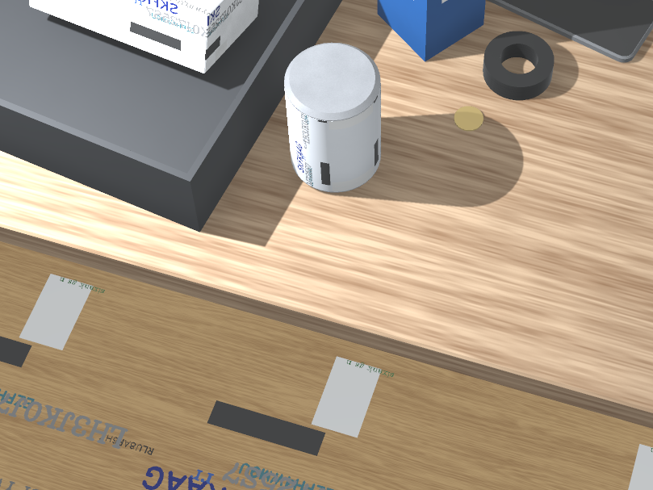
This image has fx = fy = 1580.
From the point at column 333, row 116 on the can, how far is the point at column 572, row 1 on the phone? Approximately 11.7 inches.
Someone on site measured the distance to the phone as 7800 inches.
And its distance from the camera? That 7800 inches doesn't fit this picture. I'd estimate 54.4 inches.
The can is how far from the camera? Approximately 46.8 inches.
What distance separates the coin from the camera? Approximately 52 inches.
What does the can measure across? Approximately 2.8 inches.
